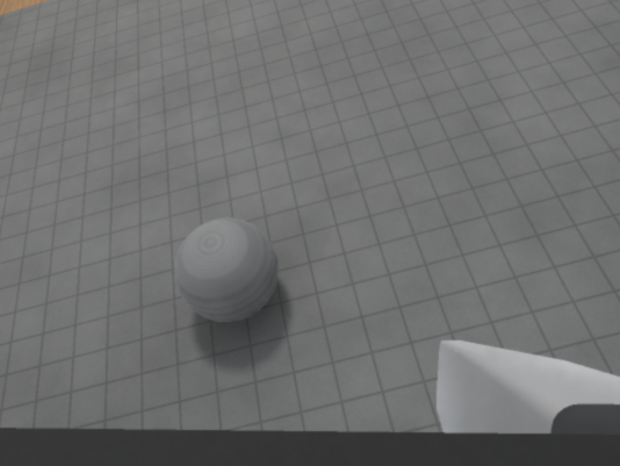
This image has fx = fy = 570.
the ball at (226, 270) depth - 21 cm
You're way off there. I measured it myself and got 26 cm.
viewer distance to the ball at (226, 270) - 26 cm
